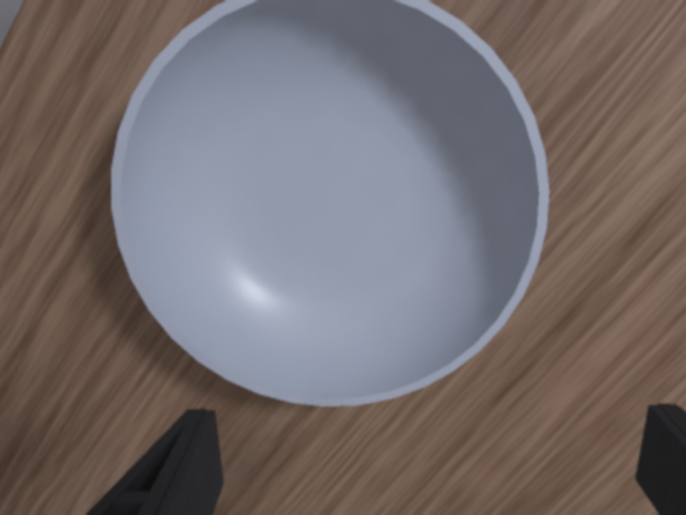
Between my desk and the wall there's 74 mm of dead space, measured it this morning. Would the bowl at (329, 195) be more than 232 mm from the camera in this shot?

no

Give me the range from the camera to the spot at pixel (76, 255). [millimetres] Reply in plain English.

The spot at pixel (76, 255) sits 206 mm from the camera.

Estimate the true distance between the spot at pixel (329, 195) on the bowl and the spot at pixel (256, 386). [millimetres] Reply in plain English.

Taking depth into account, the spot at pixel (329, 195) on the bowl and the spot at pixel (256, 386) are 71 mm apart.

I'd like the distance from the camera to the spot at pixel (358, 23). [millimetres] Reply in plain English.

The spot at pixel (358, 23) sits 161 mm from the camera.

